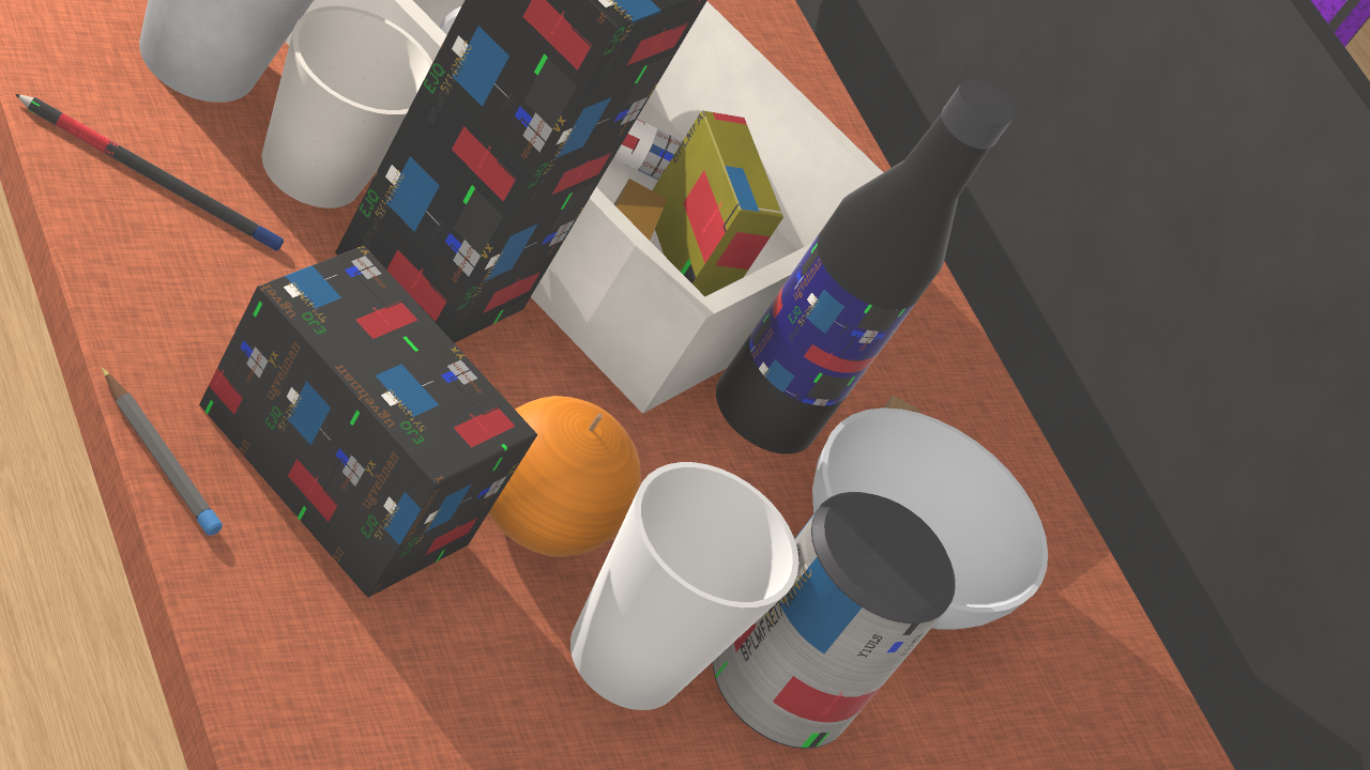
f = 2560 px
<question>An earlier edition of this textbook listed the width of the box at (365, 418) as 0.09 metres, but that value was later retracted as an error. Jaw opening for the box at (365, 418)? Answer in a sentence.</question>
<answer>The span of the box at (365, 418) from edge to edge is 0.11 metres.</answer>
